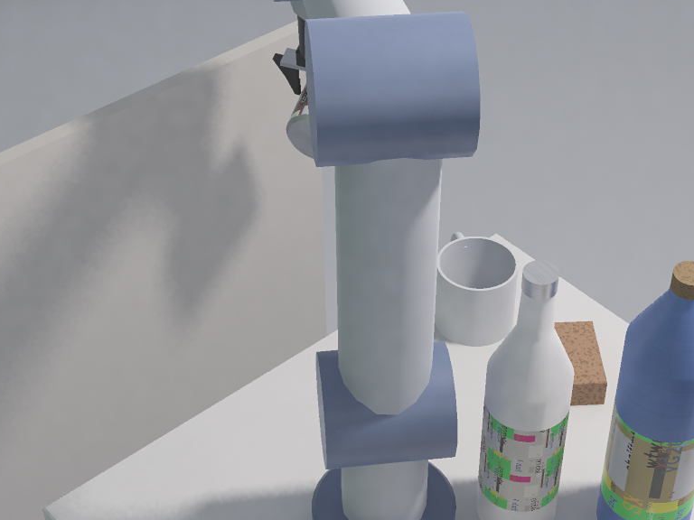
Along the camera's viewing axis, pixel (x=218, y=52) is 3.413 m out.
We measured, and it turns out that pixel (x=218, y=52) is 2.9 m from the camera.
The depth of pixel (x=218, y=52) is 2.9 m.
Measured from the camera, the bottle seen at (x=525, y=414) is 1.012 m away.
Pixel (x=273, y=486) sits 1.152 m from the camera.
